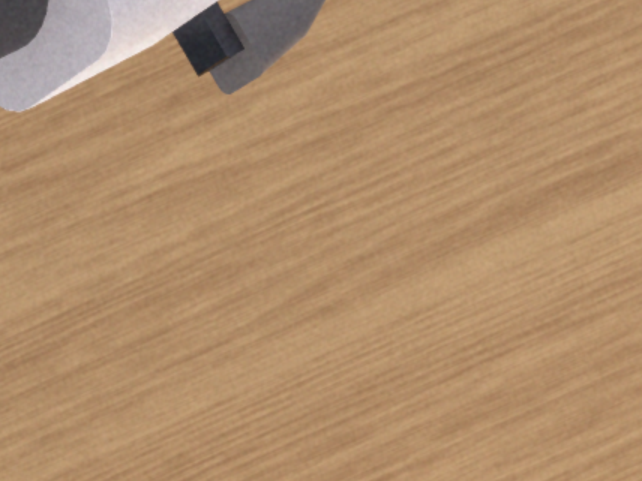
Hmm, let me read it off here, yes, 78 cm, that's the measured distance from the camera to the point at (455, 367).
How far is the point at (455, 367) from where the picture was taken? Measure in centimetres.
78 cm
